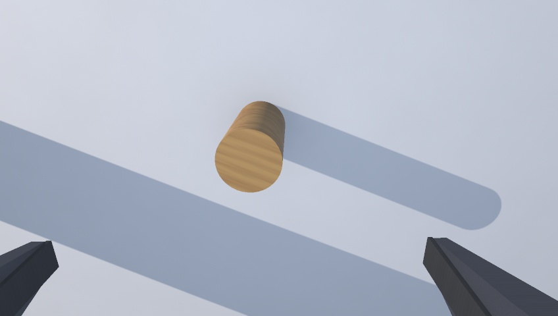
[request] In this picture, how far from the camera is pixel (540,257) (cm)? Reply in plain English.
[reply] It's 25.6cm away.
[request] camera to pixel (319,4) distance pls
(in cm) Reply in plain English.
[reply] Pixel (319,4) sits about 19.9cm away.
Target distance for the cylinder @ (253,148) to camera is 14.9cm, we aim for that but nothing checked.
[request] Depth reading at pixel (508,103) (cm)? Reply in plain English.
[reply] I'd say 21.6cm.
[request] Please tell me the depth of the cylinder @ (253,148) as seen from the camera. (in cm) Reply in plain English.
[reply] Roughly 16cm from the viewpoint.
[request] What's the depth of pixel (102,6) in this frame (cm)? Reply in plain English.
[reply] Somewhere near 20.4cm.
